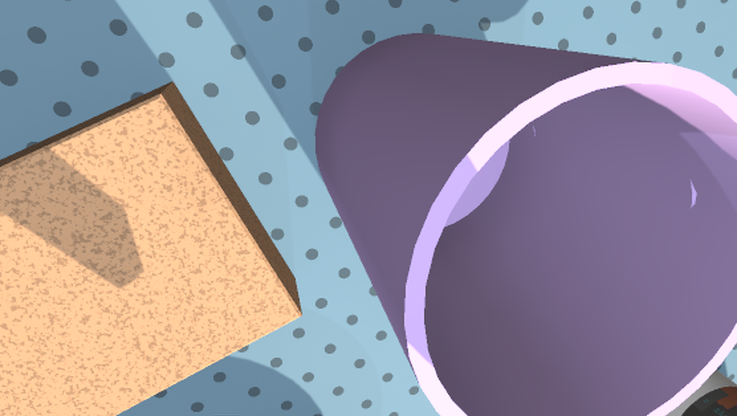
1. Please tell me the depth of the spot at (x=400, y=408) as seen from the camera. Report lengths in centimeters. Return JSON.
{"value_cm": 22.4}
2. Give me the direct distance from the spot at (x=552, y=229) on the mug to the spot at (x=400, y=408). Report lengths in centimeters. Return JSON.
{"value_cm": 10.9}
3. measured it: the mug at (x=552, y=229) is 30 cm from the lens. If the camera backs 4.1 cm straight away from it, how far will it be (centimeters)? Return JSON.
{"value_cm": 34.1}
